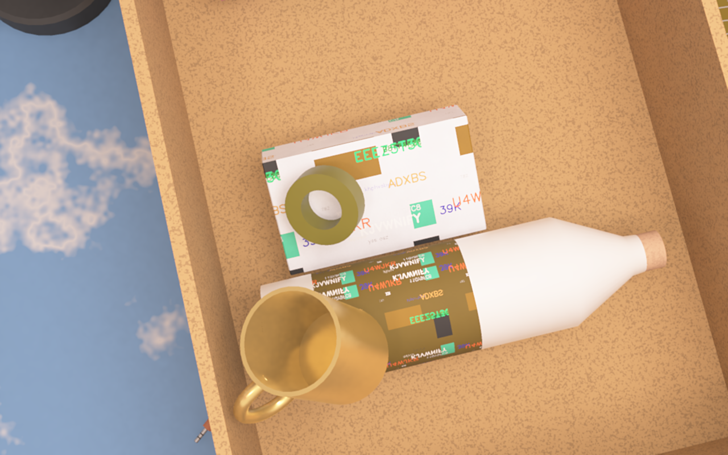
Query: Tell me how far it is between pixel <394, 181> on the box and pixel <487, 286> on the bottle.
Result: ~0.111 m
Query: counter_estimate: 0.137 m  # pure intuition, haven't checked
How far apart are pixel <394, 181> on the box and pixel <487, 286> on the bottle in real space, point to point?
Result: ~0.111 m
